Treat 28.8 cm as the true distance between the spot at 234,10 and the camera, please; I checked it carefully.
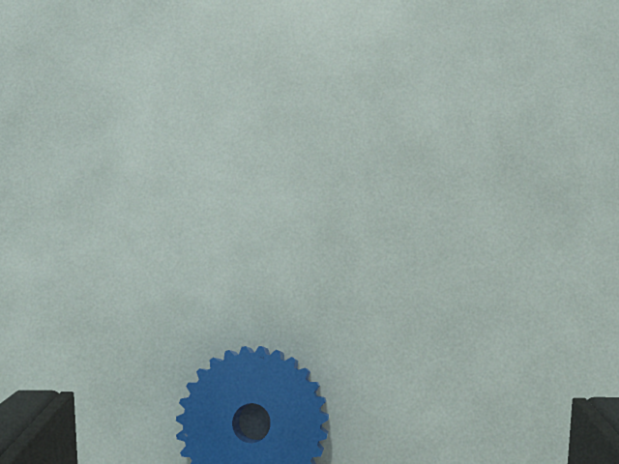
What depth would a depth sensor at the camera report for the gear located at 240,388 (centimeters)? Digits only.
24.1
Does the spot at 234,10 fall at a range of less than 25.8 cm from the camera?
no
